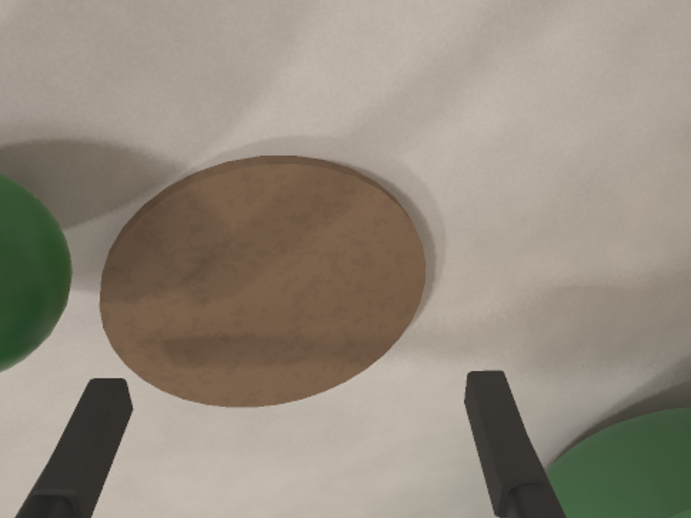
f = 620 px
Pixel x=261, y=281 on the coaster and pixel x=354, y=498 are 5.2 inches apart.
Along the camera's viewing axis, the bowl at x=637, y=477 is 8.2 inches out.
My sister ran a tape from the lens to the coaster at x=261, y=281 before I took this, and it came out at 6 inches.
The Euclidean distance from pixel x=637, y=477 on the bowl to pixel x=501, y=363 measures 2.1 inches.
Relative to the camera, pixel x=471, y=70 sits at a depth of 5.3 inches.
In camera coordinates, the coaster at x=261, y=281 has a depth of 6 inches.
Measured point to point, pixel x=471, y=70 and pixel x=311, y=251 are 2.2 inches apart.
